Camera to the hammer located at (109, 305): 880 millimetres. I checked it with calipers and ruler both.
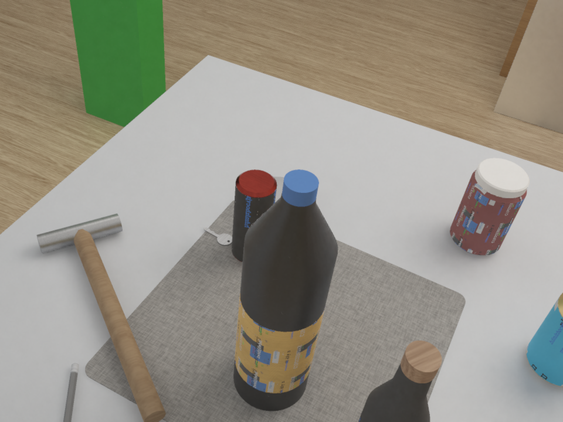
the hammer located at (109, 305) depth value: 880 millimetres.
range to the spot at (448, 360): 907 millimetres.
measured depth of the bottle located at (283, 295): 651 millimetres.
